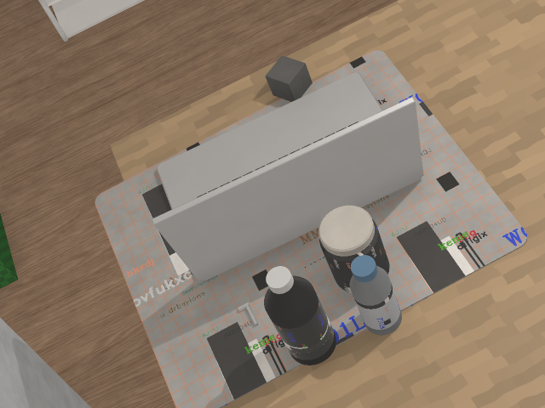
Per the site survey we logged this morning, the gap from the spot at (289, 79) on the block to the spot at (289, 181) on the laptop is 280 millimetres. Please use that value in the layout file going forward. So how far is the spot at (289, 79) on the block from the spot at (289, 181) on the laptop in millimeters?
280
